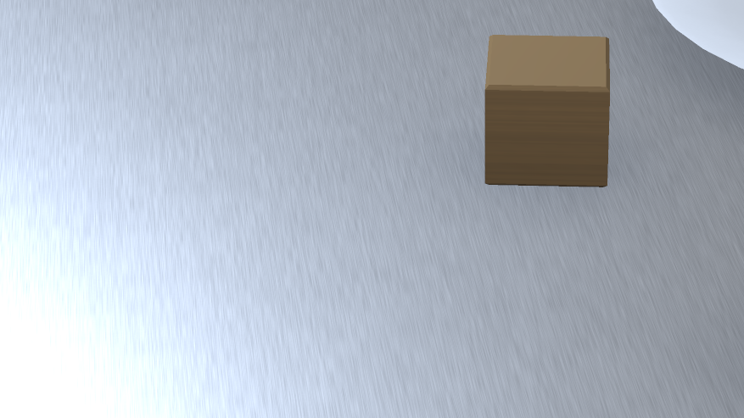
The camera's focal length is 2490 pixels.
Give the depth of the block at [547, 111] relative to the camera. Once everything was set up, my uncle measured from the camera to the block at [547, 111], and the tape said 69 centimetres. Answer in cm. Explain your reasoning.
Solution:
Depth = 69.0 cm (given)
So the depth is 69.0 cm.
